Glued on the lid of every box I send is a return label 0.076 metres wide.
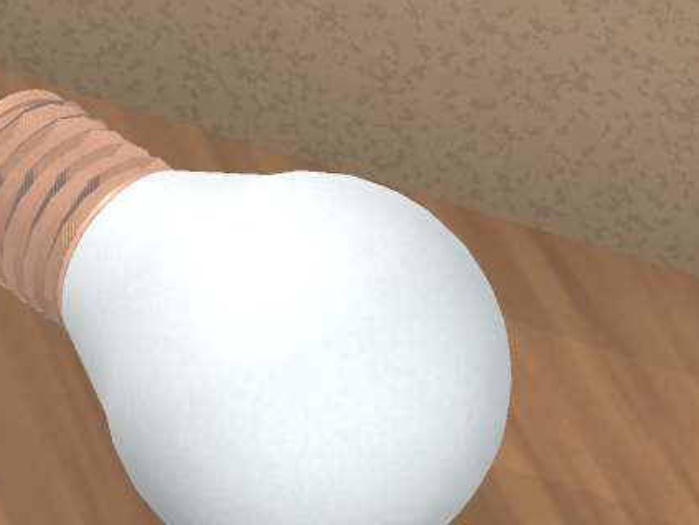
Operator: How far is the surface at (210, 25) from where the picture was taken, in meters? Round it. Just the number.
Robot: 0.39
